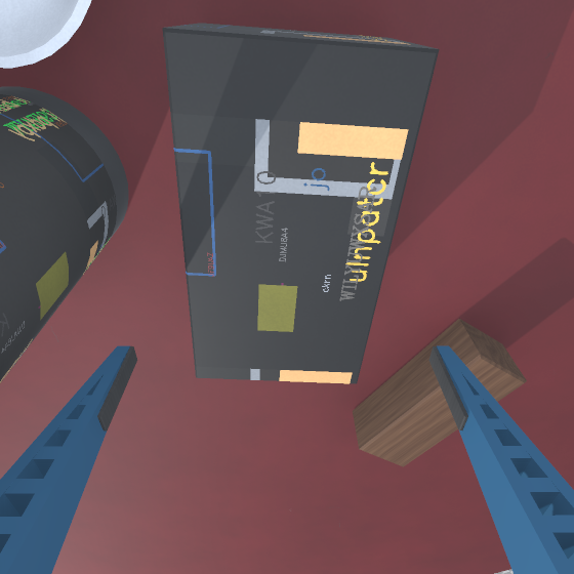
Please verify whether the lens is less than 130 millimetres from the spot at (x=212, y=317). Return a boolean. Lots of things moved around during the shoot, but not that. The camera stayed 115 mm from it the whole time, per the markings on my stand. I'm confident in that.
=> True
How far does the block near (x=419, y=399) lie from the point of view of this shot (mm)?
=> 171 millimetres
